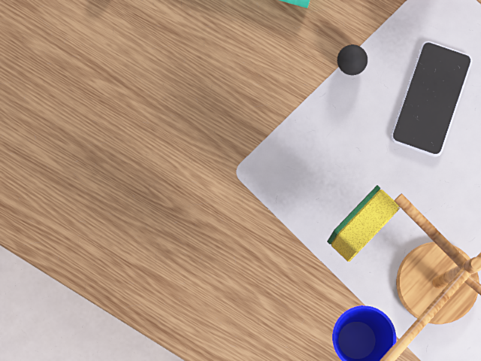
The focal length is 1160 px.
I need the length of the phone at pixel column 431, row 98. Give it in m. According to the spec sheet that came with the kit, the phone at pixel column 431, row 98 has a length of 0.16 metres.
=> 0.16
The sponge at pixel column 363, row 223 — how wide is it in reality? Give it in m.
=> 0.04
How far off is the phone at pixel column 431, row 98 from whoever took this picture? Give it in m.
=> 1.66
